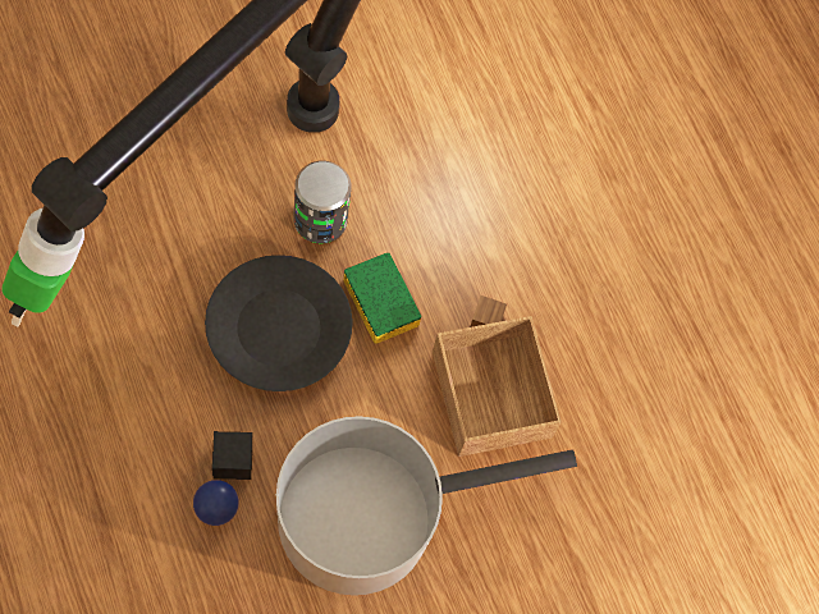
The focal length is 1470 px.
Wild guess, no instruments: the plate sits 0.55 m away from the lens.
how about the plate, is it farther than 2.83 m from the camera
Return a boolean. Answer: False
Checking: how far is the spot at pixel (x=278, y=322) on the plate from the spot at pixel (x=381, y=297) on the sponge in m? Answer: 0.14 m.
